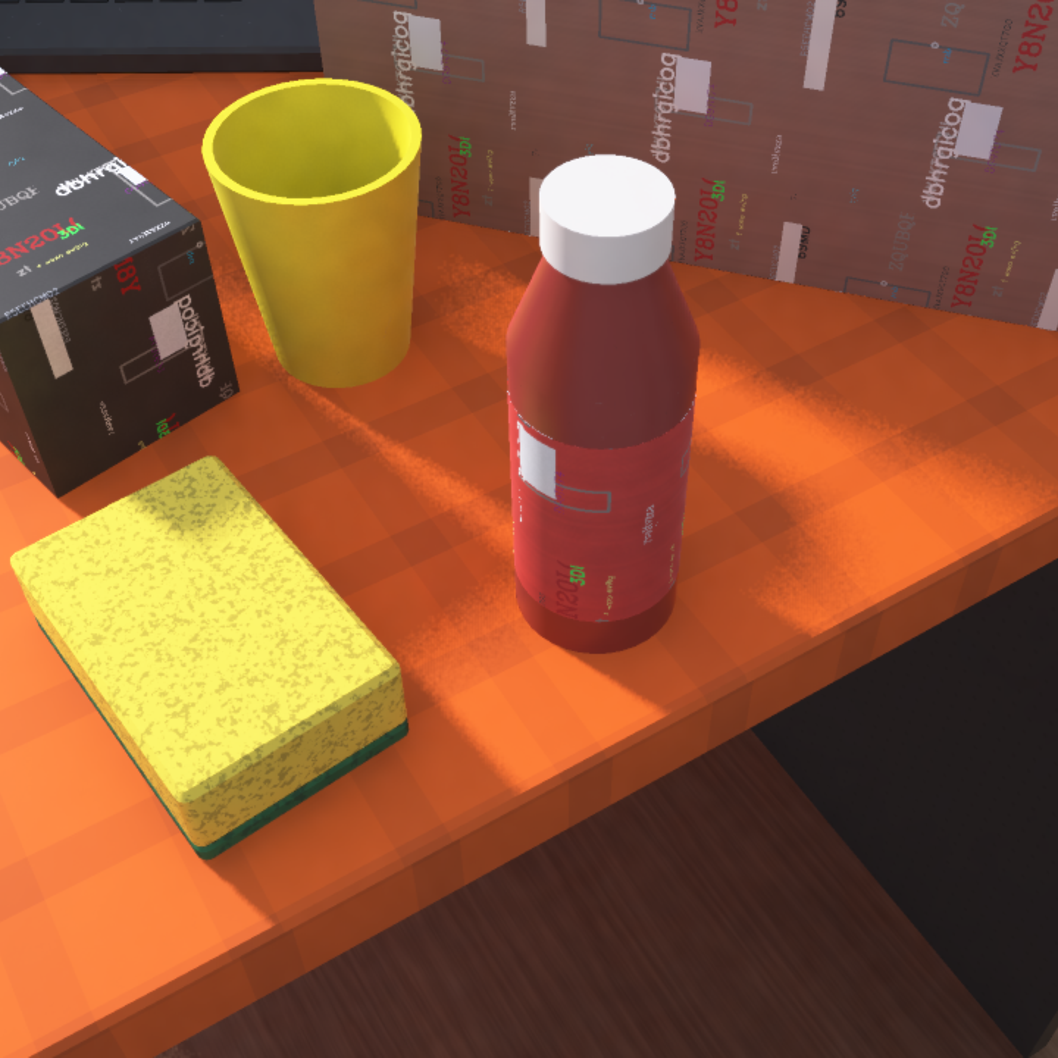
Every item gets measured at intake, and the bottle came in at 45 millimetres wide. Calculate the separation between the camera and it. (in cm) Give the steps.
True size = 4.5 cm, as given
Edge pixels: (509, 396), (692, 412)
Apparent size = √((692 − 509)² + (412 − 396)²) = 184 px
Focal length ≈ 1450 px
Distance = focal length × true size / apparent size = 1450 × 4.5 / 184 = 35.5 cm
